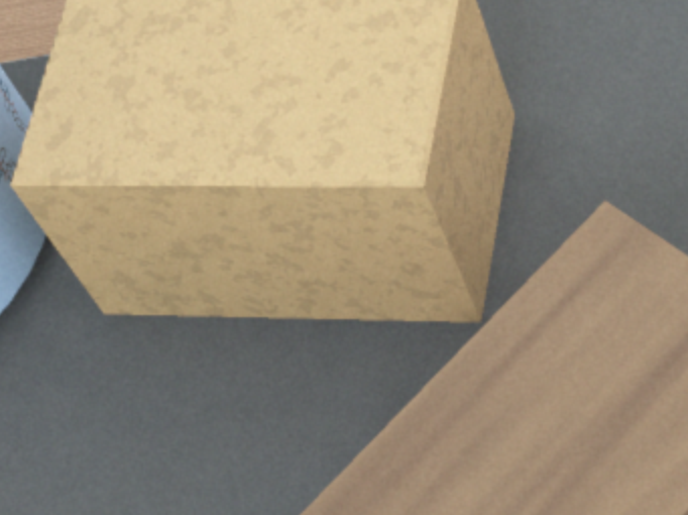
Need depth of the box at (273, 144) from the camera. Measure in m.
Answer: 0.319
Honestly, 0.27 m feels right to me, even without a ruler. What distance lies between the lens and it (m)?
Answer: 0.319
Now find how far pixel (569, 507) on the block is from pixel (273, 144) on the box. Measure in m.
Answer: 0.079
